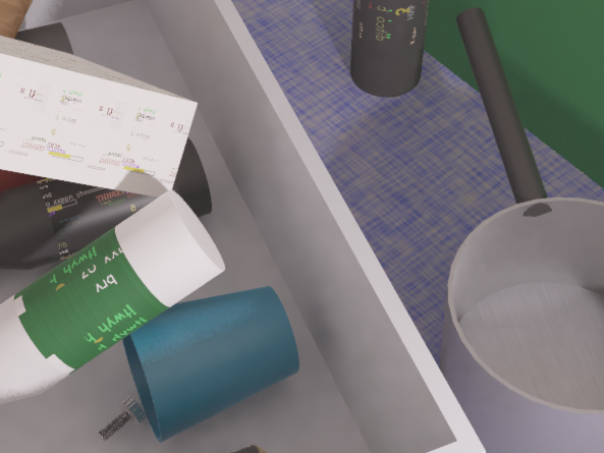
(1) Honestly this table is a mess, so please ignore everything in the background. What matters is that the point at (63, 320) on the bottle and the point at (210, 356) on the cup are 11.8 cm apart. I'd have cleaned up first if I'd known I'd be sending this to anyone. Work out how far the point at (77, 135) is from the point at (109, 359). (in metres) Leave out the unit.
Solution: 0.234
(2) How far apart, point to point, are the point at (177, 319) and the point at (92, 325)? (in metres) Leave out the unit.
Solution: 0.082
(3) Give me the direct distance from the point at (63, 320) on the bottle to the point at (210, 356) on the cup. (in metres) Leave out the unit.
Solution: 0.118
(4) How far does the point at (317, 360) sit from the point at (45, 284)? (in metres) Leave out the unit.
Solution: 0.255
